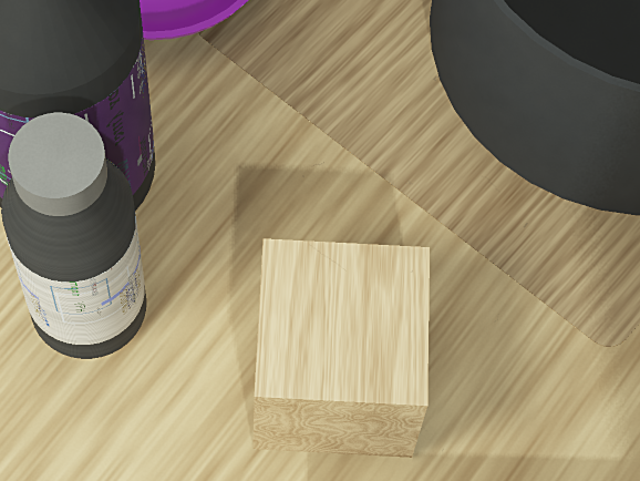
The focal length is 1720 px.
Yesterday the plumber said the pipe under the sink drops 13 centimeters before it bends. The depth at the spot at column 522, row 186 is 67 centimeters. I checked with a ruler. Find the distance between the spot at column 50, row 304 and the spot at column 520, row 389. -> 17.6 centimeters.
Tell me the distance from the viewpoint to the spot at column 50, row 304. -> 58.9 centimeters.
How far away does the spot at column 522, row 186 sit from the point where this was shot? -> 67 centimeters.
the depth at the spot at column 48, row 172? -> 52.9 centimeters.
